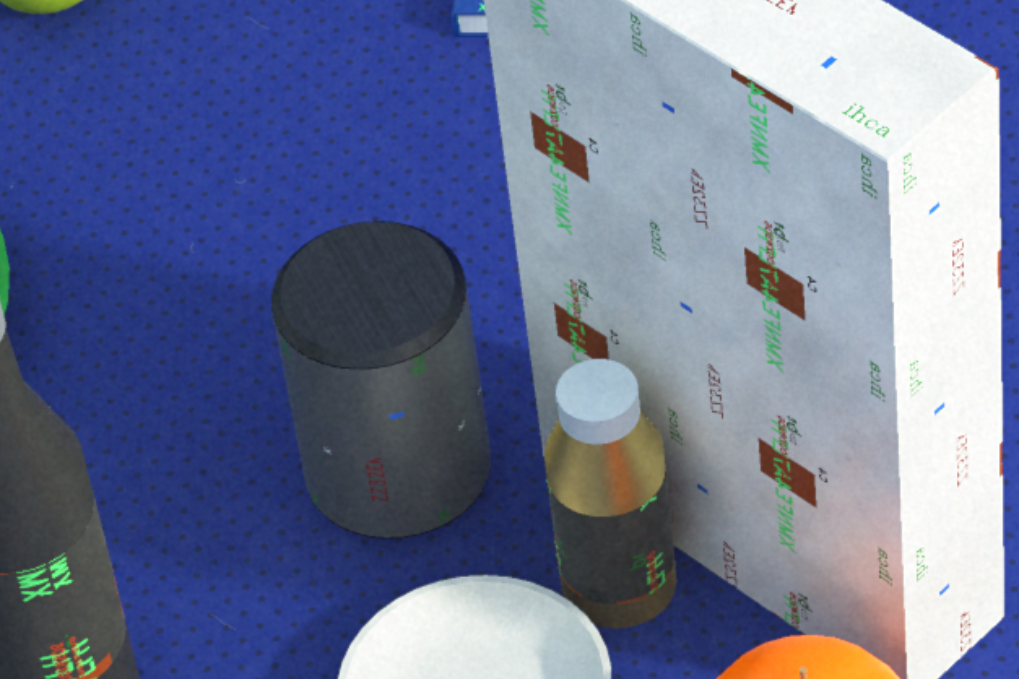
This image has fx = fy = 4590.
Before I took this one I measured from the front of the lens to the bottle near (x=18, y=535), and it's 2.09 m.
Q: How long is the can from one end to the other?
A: 0.16 m.
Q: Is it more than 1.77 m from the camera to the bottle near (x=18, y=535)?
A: yes
